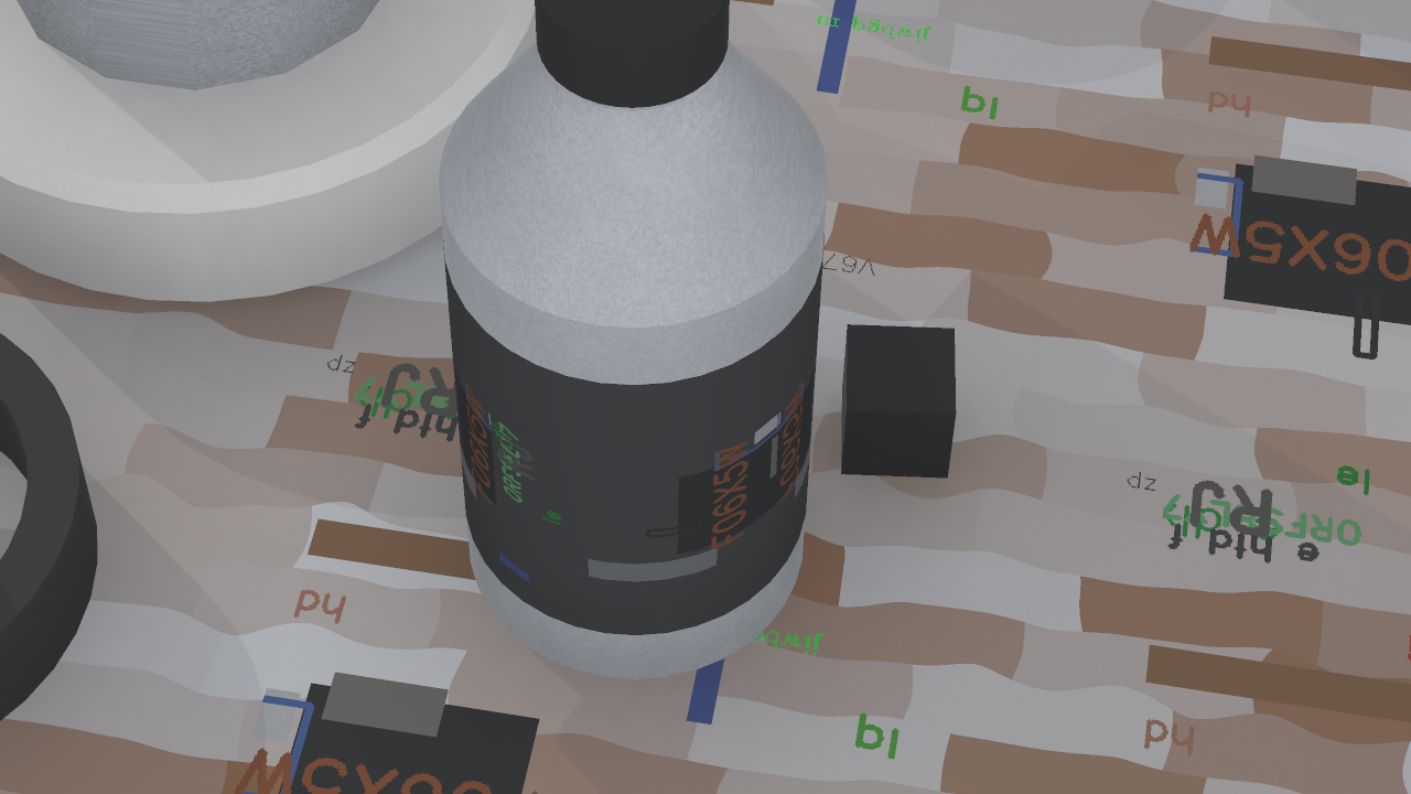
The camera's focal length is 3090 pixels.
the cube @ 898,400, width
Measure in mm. 21 millimetres
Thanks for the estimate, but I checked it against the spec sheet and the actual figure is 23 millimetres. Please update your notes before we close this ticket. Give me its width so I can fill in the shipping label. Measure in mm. 23 millimetres
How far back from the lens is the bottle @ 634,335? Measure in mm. 530 millimetres
